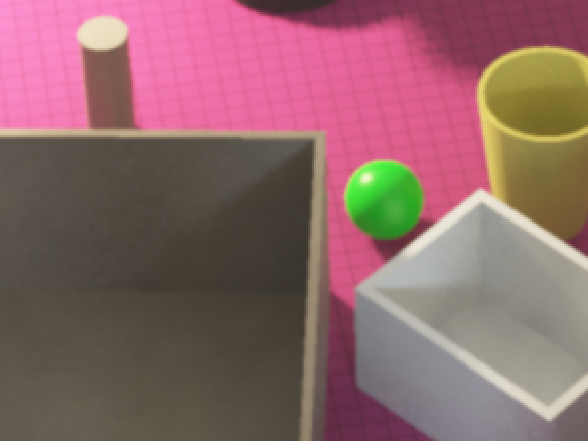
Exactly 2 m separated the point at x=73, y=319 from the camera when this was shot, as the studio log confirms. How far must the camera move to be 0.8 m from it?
1.2 m.
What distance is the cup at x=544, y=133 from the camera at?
Approx. 2.05 m.
